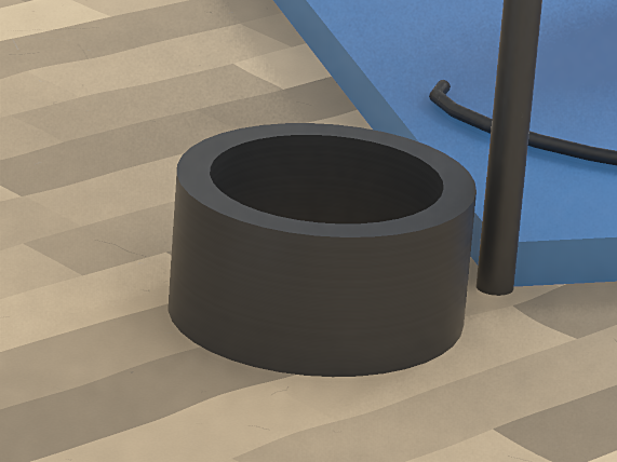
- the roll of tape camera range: 108.7 cm
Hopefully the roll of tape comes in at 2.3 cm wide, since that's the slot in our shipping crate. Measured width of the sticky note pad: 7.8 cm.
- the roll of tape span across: 9.6 cm
